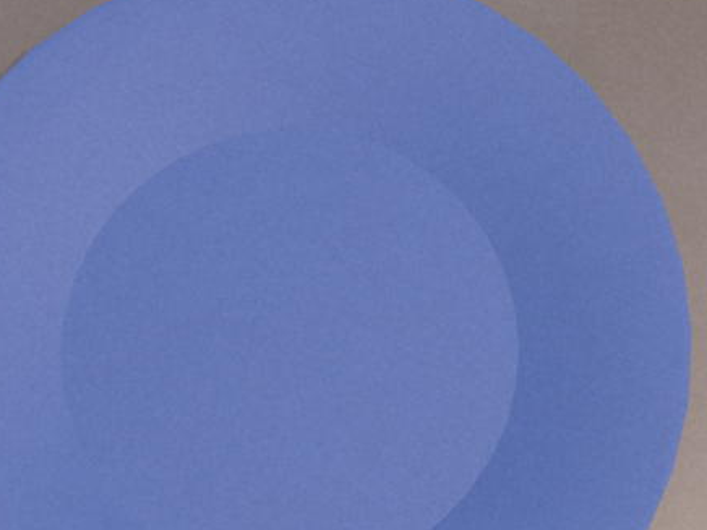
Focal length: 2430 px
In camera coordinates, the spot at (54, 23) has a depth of 31 inches.
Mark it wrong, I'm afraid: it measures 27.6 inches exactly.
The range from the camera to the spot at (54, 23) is 27.6 inches.
